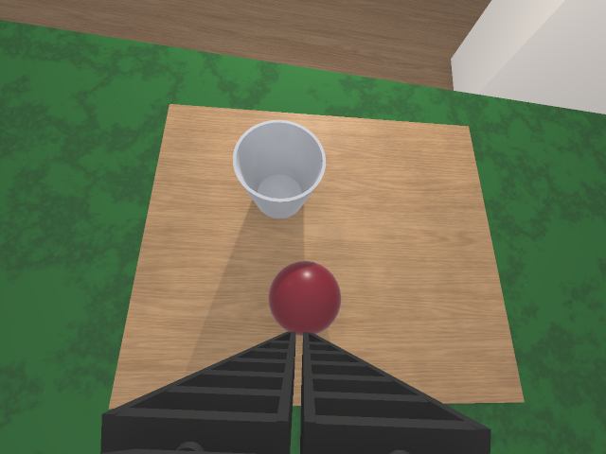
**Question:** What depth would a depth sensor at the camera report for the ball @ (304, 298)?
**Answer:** Looks like 0.22 m.

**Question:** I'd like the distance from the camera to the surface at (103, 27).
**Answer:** It's about 1.131 m away.

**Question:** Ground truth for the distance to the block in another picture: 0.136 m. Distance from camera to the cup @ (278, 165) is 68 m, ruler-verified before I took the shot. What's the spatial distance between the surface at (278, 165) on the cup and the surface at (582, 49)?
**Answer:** 1.17 m or so.

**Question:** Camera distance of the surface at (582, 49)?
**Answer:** It's 0.833 m away.

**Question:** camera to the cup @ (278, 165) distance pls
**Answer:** 68 m can't be right. It looks like about 0.31 m.

